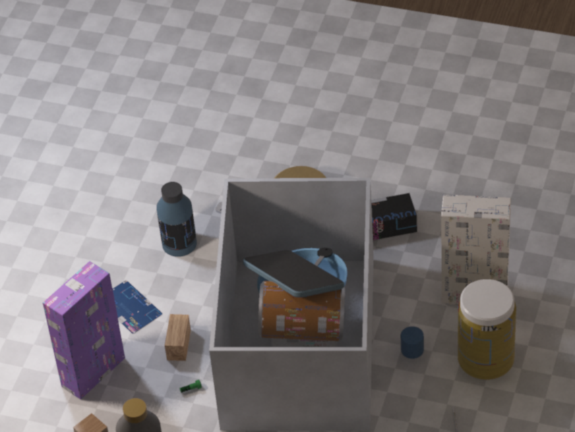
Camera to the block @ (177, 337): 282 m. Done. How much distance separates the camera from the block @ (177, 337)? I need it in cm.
Roughly 282 centimeters. The 282 m figure must have the wrong number or unit.
